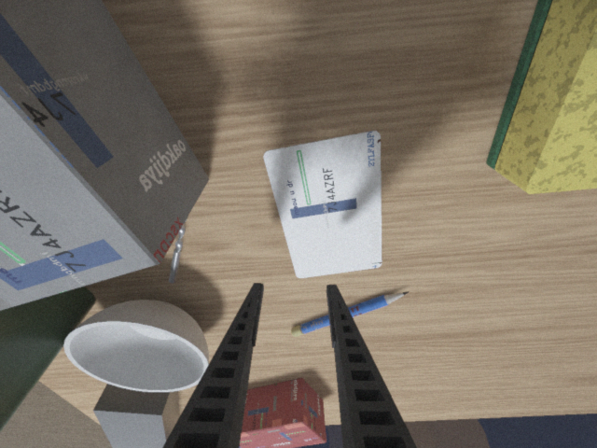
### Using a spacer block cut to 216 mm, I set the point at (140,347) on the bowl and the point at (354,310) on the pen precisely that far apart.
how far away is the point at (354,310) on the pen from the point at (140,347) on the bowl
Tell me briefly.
216 mm

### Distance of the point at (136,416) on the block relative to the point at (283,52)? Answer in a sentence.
I get 374 mm.

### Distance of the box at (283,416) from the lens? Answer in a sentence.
The depth is 309 mm.

